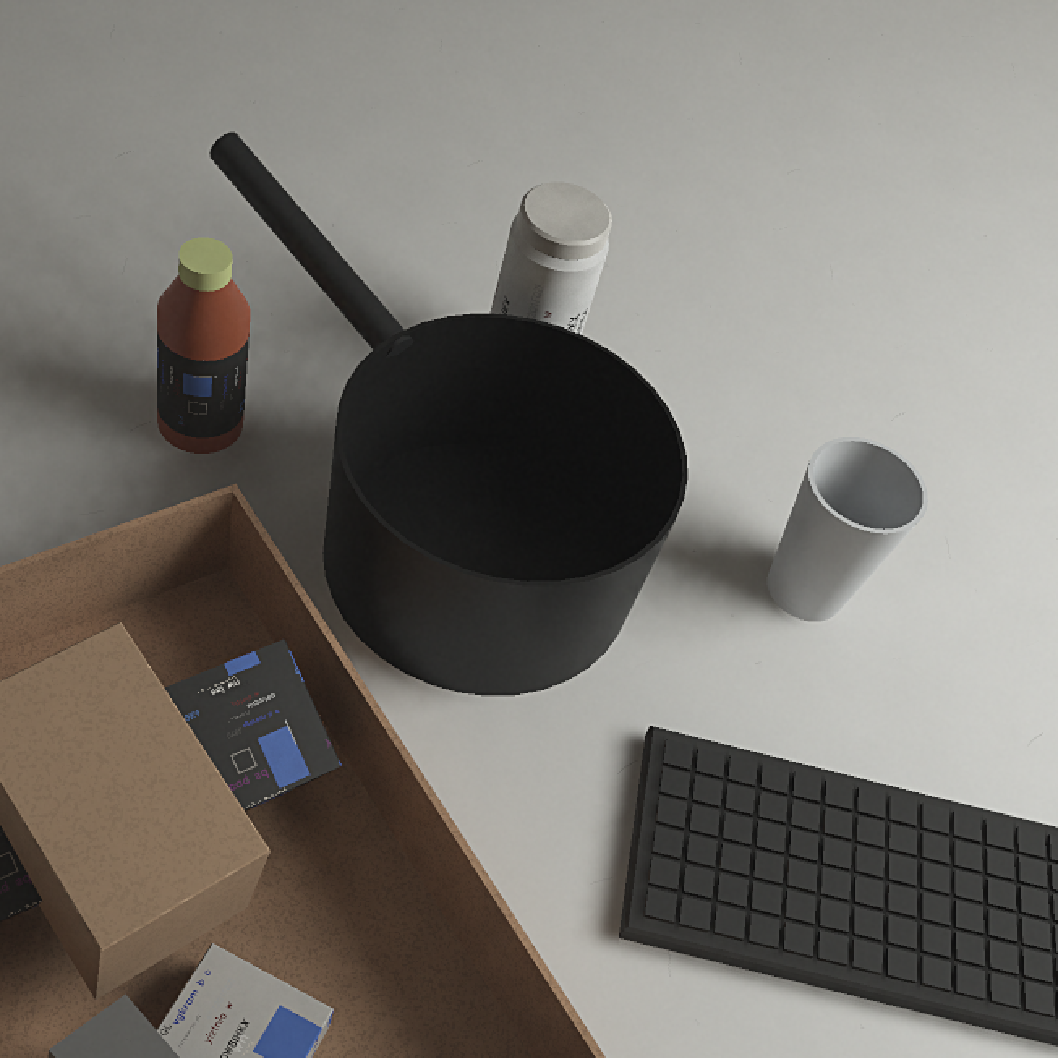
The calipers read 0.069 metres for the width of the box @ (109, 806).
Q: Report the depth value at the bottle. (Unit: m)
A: 0.628
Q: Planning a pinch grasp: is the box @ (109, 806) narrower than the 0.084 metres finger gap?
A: Yep
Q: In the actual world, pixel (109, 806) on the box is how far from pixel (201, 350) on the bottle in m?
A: 0.234
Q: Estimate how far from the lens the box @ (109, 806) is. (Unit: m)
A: 0.467
